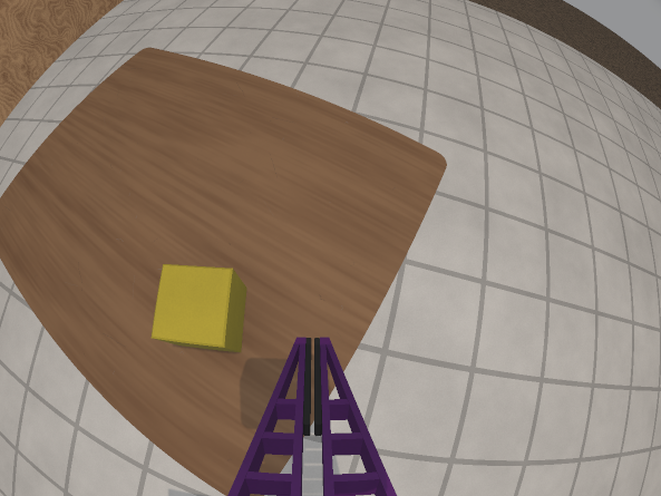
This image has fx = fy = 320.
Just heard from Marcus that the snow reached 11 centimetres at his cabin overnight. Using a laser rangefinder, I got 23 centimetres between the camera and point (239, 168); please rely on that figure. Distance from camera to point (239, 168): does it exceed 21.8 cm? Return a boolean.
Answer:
true
